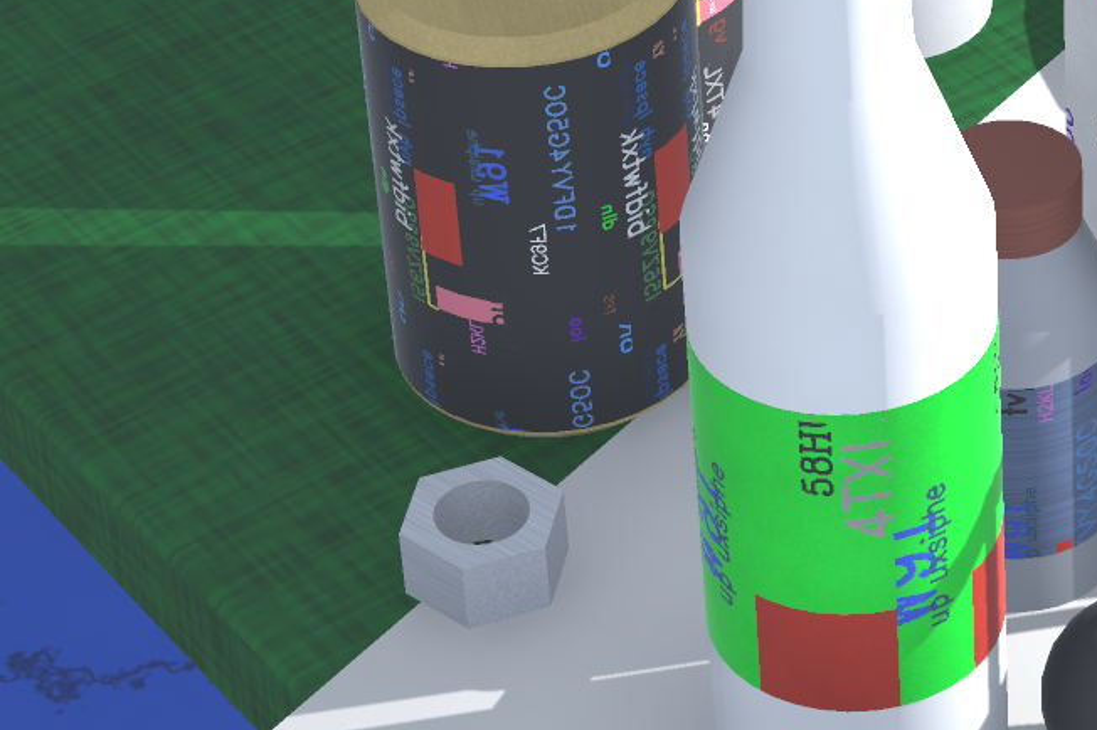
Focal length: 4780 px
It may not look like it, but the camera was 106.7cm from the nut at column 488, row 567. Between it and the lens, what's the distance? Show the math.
Depth ≈ 106.7 cm (your figure)
So the depth is 106.7 cm.
